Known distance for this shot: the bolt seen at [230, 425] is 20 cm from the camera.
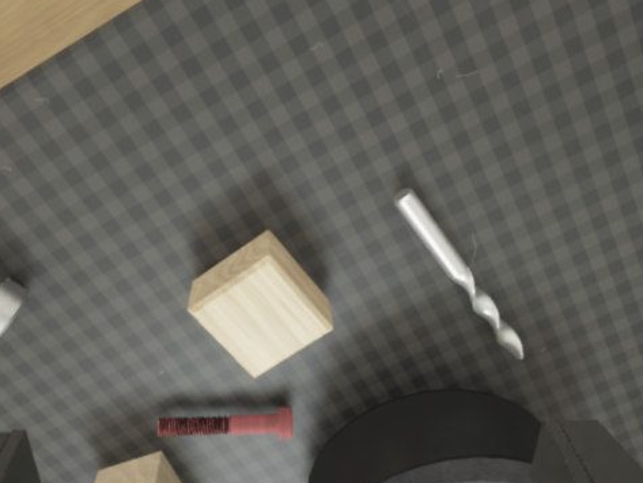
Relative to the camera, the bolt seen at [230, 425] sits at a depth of 20 cm.
